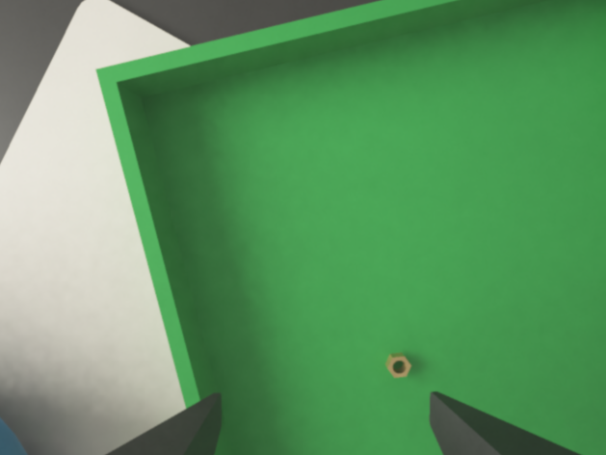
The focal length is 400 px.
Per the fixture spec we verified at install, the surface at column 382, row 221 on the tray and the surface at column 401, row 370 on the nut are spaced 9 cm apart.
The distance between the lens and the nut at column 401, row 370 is 23.7 cm.
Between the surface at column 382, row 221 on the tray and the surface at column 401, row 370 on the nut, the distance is 9 cm.
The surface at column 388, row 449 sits 24.4 cm from the camera.
